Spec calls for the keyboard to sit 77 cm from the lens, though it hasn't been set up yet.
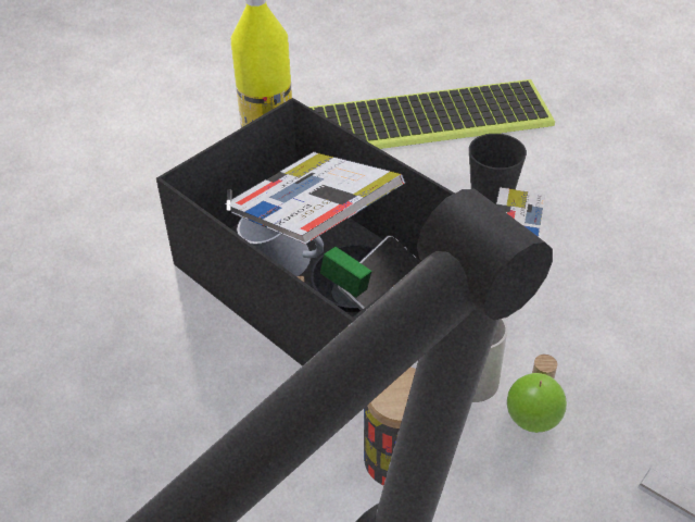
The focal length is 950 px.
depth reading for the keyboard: 165 cm.
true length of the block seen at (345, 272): 7 cm.
